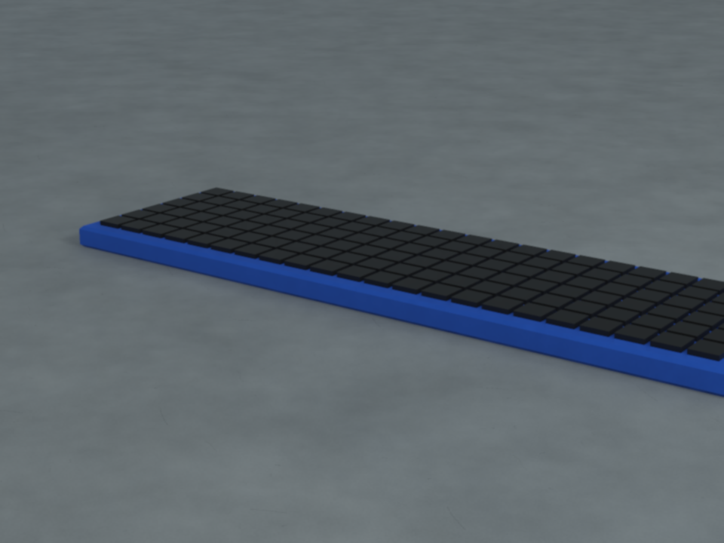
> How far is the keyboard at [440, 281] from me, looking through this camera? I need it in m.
0.753 m
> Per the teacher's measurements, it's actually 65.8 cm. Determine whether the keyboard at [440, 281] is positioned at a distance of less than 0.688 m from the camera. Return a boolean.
true
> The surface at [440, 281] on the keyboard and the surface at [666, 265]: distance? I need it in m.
0.145 m
